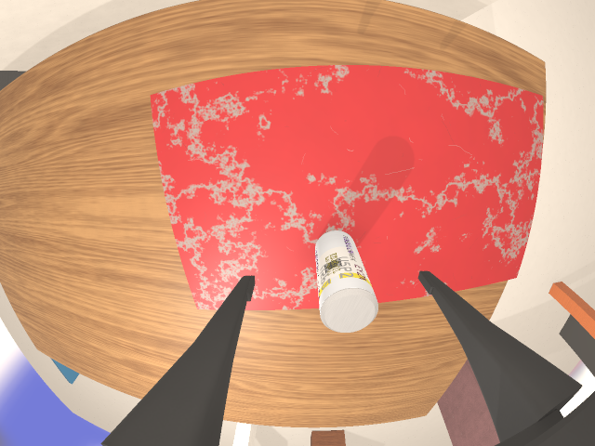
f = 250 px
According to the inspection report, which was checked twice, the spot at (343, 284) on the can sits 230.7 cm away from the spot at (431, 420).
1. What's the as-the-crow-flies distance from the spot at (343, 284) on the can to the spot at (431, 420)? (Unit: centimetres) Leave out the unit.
230.7
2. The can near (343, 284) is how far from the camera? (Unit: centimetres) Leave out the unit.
17.4
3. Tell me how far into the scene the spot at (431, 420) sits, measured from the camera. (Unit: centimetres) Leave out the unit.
145
